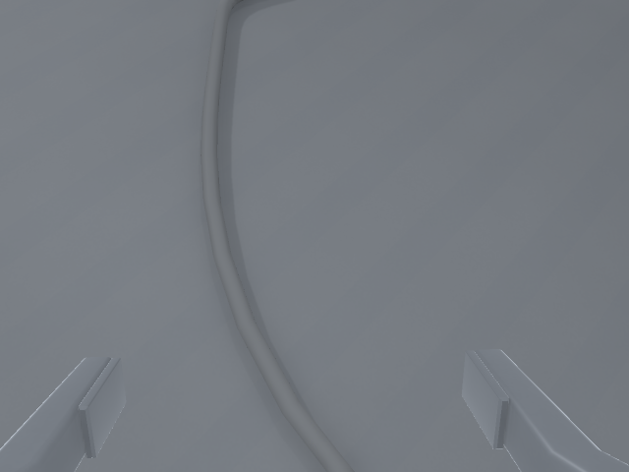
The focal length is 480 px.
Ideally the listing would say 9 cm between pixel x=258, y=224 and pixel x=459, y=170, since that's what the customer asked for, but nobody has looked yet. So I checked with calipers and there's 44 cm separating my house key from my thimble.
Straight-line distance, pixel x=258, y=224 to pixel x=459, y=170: 7 cm.
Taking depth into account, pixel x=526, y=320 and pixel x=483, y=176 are 5 cm apart.
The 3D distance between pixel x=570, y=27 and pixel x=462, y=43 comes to 5 cm.
